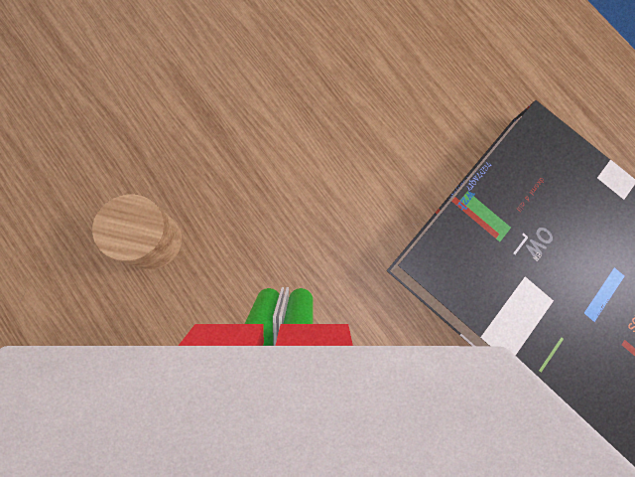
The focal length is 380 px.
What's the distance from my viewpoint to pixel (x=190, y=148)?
approximately 26.9 cm
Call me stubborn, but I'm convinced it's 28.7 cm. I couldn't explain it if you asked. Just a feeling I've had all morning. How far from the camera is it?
approximately 26.9 cm
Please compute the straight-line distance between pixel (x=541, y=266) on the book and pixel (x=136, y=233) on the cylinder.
approximately 25 cm
